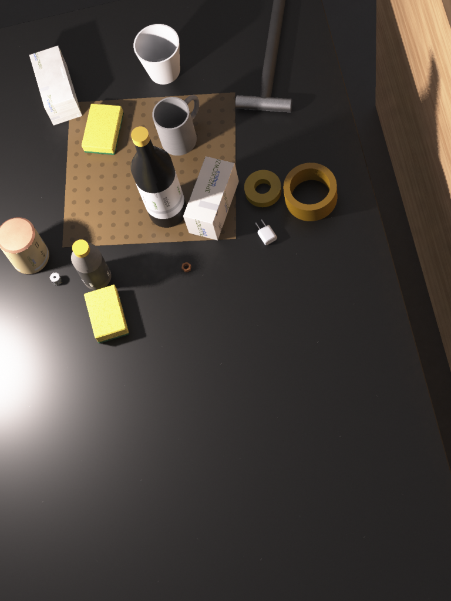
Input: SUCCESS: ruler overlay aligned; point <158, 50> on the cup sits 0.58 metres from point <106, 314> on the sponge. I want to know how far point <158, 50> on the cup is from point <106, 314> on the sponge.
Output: 0.58 metres.
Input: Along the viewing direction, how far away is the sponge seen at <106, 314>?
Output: Roughly 2.18 metres.
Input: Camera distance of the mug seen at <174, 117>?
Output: Roughly 2.31 metres.
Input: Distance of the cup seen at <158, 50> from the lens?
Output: Roughly 2.38 metres.
